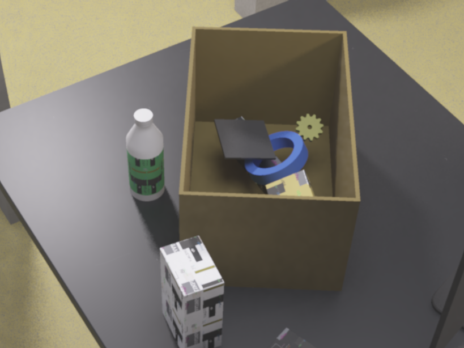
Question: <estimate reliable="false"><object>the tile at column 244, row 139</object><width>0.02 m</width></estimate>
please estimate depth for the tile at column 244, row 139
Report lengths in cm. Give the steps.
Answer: True span ≈ 9.0 cm
Endpoints: (219, 139), (270, 140)
Span in the image = √((270 - 219)² + (140 - 139)²) = 51 px
Focal length ≈ 950 px
Depth = focal length × true span / span in the image = 950 × 9.0 / 51 = 167.6 cm
